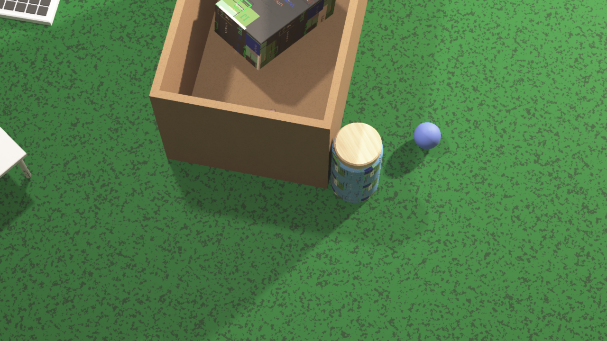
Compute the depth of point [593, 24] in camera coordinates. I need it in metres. 1.86 meters
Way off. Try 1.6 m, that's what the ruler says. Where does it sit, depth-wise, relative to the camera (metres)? 1.6 meters
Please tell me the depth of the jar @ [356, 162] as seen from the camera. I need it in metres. 1.38 meters
